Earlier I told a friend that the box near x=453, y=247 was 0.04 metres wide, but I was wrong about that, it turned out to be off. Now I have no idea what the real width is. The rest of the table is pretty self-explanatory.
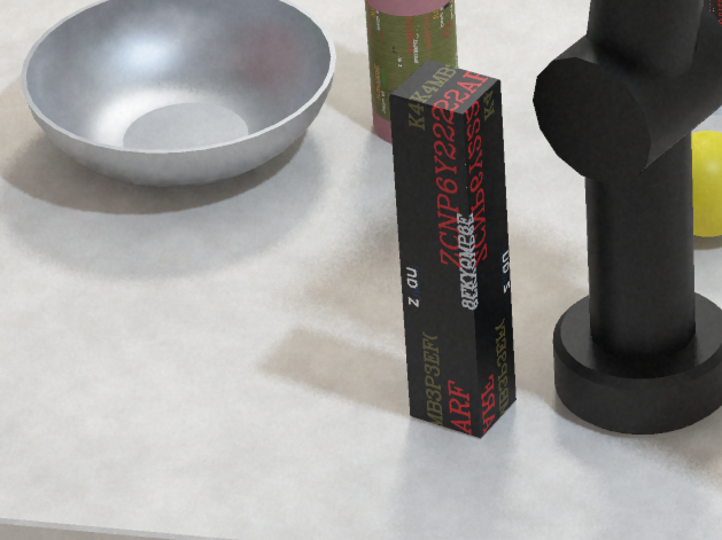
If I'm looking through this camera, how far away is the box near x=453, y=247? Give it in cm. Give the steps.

Actual size: about 5.4 cm
Edges: (400, 251), (508, 246)
Size in the image = sqrt((508 - 400)^2 + (251 - 246)^2) = 108 px
Focal length: about 4320 px
Distance from the camera = focal length * actual size / size in the image = 4320 * 5.4 / 108 = 216.0 cm
